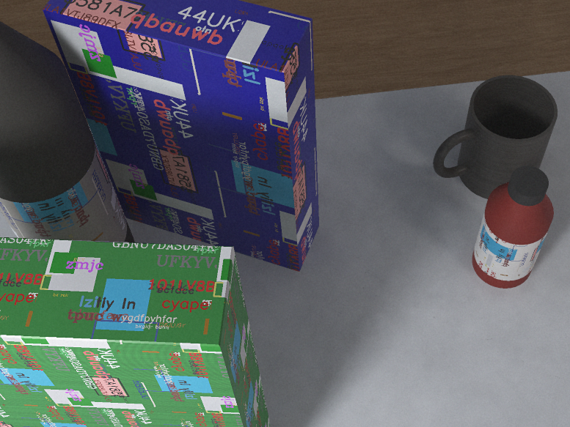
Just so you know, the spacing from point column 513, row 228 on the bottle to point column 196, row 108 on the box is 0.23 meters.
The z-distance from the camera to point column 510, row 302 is 0.62 meters.
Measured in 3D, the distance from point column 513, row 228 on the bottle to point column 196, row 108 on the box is 0.23 meters.
